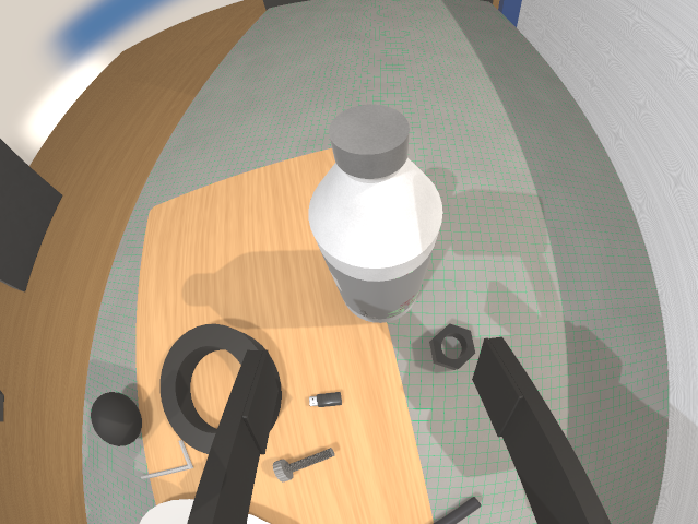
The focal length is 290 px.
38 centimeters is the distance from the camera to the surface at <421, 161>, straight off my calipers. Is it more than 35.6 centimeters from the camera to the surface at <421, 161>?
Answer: Yes
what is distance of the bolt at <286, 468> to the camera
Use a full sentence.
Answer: The range from the camera to the bolt at <286, 468> is 23 centimeters.
